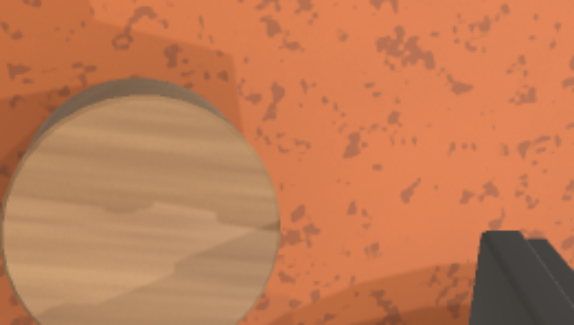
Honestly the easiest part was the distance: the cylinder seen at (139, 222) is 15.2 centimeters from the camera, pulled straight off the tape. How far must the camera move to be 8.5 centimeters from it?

That comes to 6.7 centimeters.

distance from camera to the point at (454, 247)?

Depth: 20.7 centimeters.

